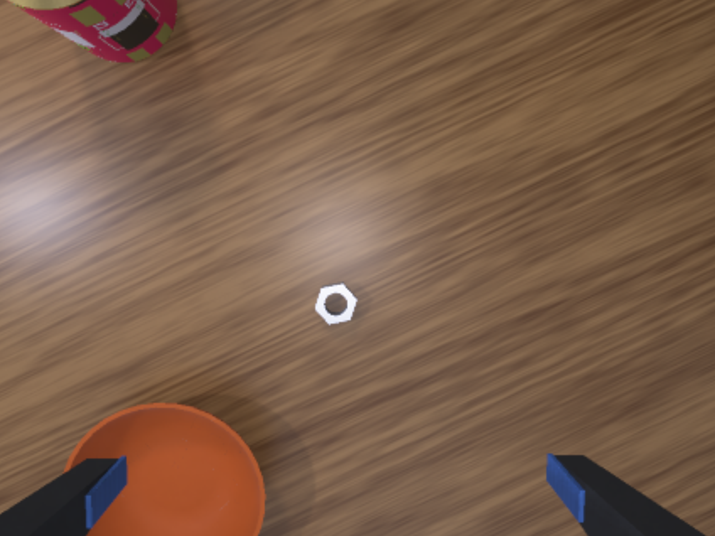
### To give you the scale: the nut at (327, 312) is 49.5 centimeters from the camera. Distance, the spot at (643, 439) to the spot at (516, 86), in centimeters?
34.9 centimeters

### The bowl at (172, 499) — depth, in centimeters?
52 centimeters

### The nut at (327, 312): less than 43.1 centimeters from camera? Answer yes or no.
no

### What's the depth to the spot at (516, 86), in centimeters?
49.6 centimeters

